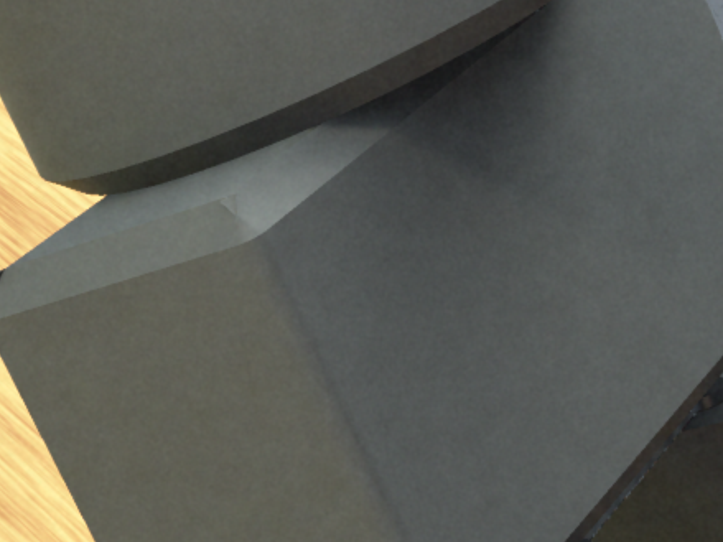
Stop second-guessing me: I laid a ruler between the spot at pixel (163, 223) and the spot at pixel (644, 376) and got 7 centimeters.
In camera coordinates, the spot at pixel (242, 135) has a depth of 29 centimeters.
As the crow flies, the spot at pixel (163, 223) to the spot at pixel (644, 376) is 7 centimeters.
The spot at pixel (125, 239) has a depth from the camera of 28 centimeters.
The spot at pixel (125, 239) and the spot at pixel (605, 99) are 7 centimeters apart.
